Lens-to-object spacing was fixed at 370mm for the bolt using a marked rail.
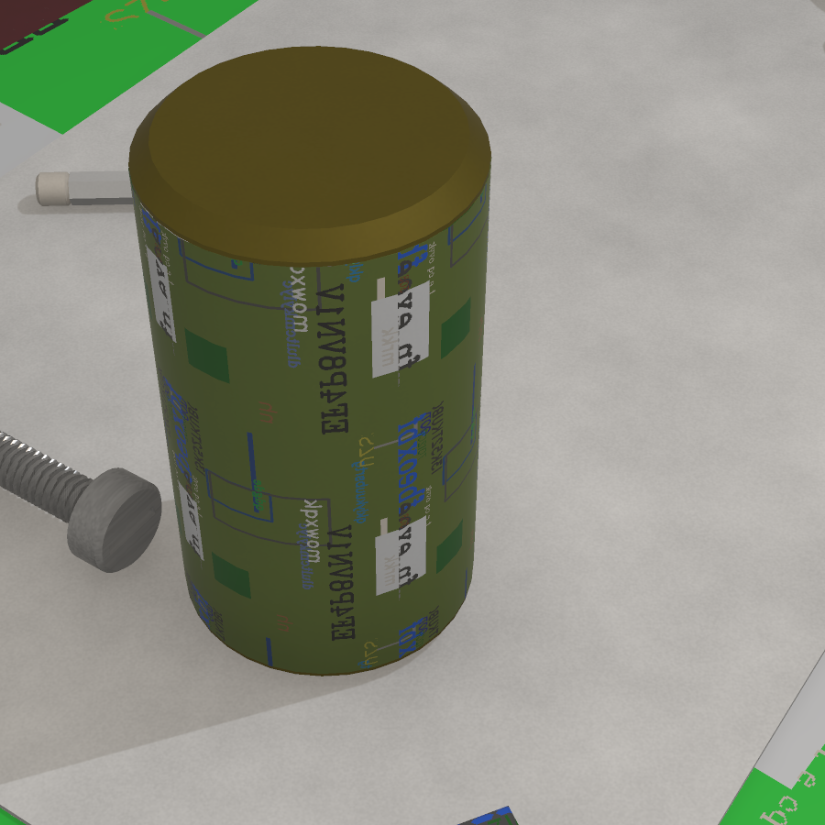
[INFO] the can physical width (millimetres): 63
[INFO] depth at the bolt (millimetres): 370
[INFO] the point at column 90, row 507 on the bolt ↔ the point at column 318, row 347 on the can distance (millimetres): 101
